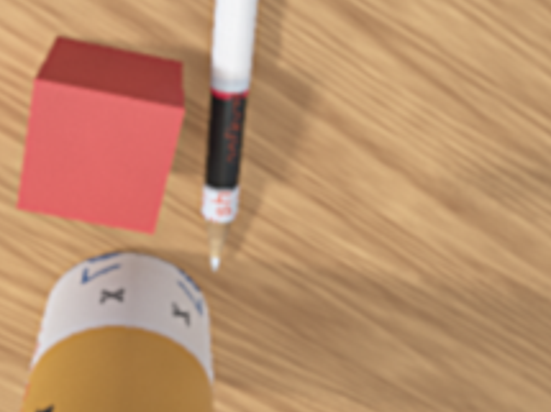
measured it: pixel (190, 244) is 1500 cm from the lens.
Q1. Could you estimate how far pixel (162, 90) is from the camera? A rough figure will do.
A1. Pixel (162, 90) sits about 17 cm away.

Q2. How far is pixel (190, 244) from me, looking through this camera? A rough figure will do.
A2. That 1500 cm doesn't fit this picture. I'd estimate 22 cm.

